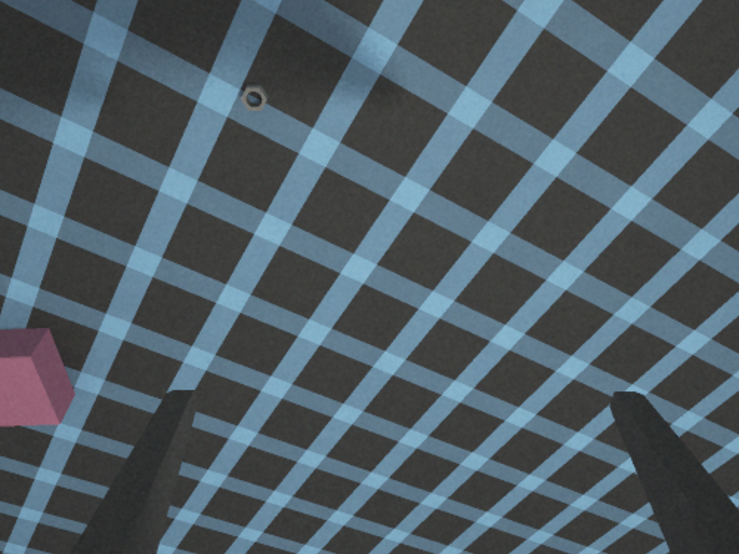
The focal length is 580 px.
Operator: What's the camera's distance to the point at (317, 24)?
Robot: about 23.2 cm
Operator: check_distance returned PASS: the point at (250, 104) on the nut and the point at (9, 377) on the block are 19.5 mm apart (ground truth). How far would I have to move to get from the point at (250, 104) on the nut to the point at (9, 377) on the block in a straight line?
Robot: It looks closer to 19.5 cm, so I'd double-check that 19.5 mm.
